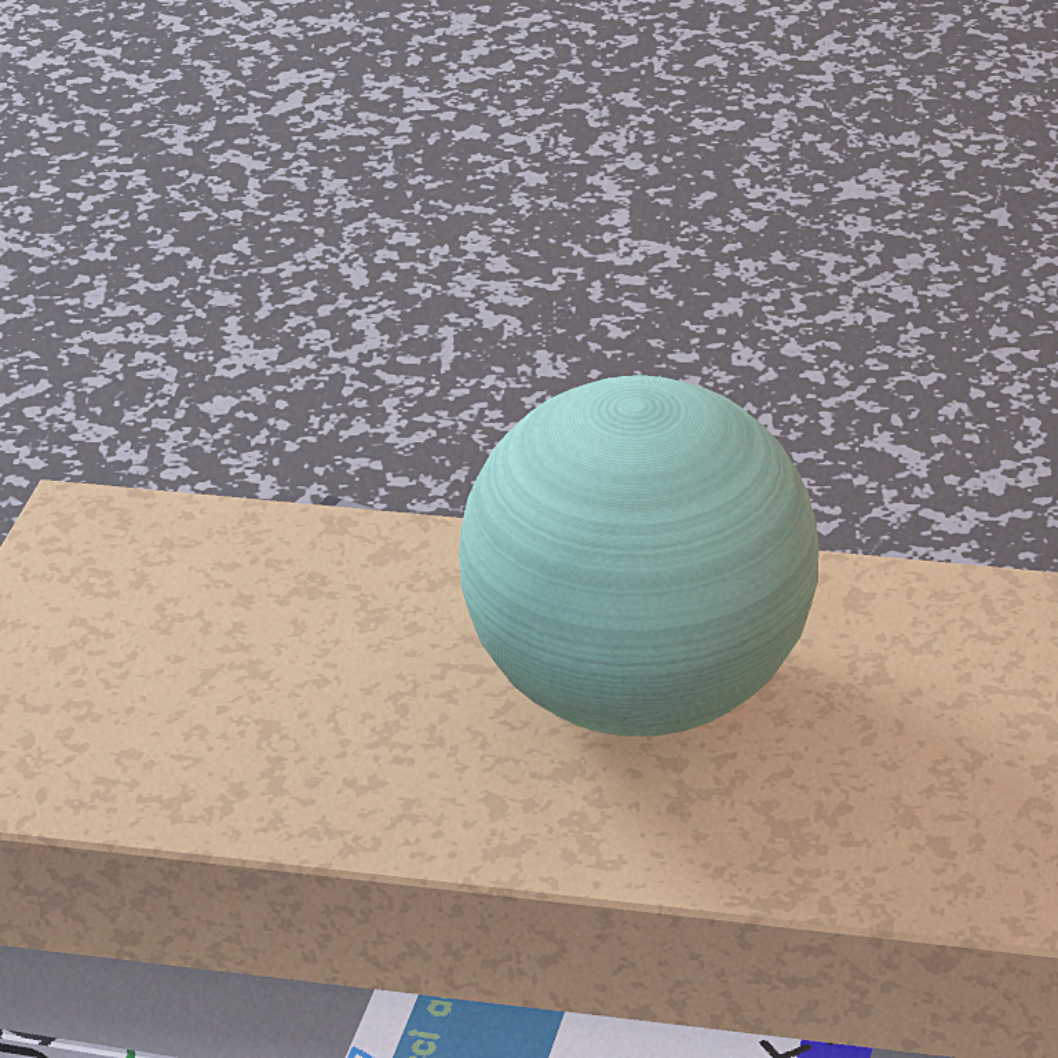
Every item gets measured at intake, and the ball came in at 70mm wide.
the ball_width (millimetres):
70
